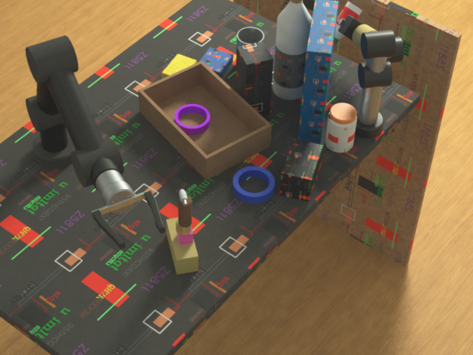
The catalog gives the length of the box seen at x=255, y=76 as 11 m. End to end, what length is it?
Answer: It looks closer to 0.17 m, so I'd double-check that 11 m.
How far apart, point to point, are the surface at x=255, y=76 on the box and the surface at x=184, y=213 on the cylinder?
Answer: about 0.49 m
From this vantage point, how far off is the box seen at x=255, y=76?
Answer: about 2.57 m
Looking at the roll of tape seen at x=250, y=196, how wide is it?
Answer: about 0.1 m
